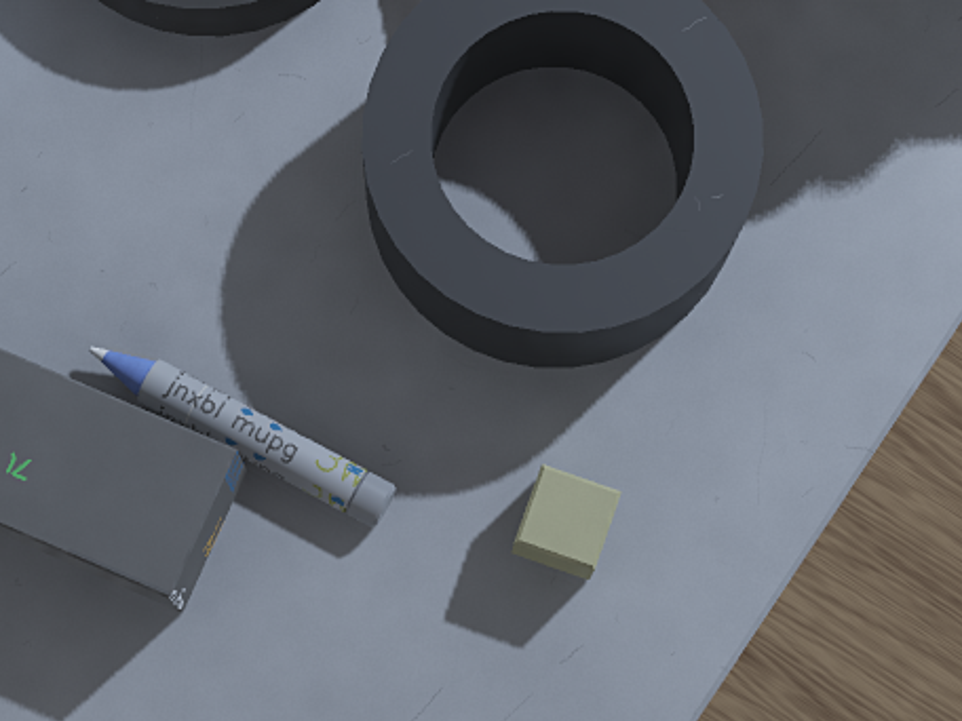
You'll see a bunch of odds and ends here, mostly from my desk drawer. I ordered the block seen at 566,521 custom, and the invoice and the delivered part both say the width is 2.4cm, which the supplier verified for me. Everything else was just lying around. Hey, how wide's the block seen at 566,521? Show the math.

Physical size ≈ 2.4 cm (given)
So the width is 2.4 cm.
